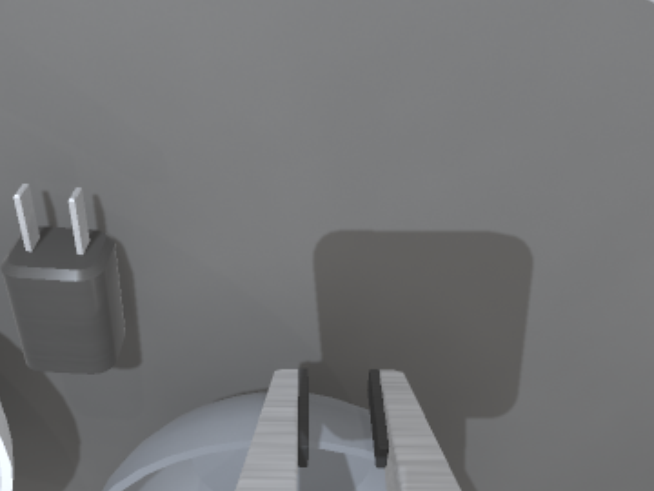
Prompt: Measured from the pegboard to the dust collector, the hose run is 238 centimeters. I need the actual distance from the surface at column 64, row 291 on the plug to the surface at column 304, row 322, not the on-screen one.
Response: approximately 7 centimeters

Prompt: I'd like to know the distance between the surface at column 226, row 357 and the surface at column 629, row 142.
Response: approximately 13 centimeters

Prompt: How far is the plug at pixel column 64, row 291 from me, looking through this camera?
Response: approximately 15 centimeters

